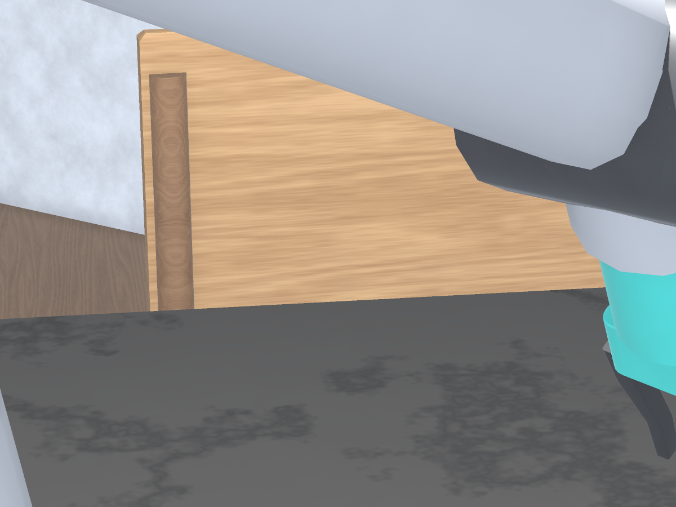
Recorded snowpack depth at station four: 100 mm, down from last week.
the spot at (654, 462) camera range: 1388 mm
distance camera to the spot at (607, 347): 1146 mm
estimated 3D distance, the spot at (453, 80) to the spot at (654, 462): 580 mm
